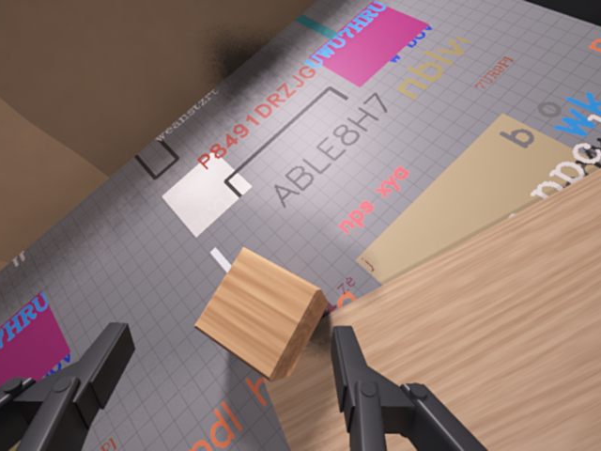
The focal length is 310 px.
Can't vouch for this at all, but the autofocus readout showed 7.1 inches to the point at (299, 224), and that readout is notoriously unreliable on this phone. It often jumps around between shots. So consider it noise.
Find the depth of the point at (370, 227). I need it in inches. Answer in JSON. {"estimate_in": 7.6}
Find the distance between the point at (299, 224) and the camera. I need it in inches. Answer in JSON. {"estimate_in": 8}
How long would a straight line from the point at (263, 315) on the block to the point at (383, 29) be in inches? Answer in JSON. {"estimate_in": 9.6}
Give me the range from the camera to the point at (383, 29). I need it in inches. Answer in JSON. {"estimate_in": 10}
